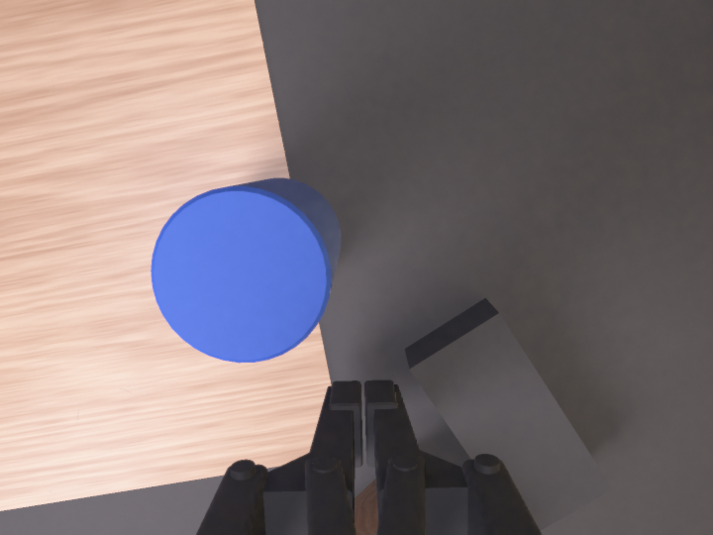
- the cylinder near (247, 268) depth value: 3.9 inches
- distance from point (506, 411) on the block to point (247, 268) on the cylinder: 3.2 inches
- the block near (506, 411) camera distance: 5.6 inches
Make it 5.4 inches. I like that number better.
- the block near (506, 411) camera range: 5.6 inches
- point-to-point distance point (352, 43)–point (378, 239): 2 inches
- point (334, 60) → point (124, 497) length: 5.5 inches
